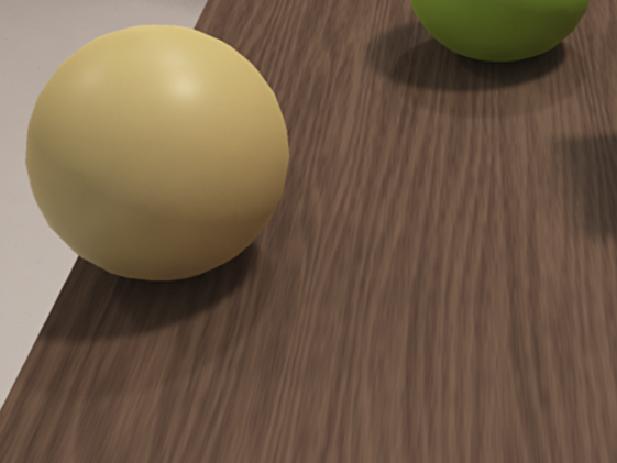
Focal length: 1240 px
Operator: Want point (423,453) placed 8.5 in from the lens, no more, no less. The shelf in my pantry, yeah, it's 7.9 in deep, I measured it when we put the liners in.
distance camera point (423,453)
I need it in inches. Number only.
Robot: 10.8
